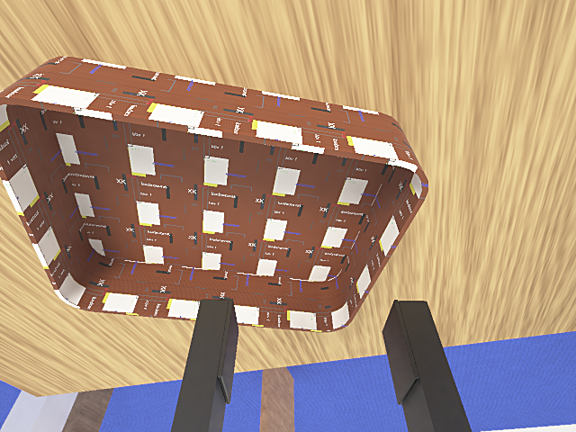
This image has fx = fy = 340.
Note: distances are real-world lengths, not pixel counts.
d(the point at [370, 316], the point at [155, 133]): 0.29 meters
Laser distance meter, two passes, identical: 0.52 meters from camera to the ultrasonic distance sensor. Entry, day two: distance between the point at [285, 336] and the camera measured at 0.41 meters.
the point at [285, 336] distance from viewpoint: 0.41 meters
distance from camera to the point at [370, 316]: 0.38 meters
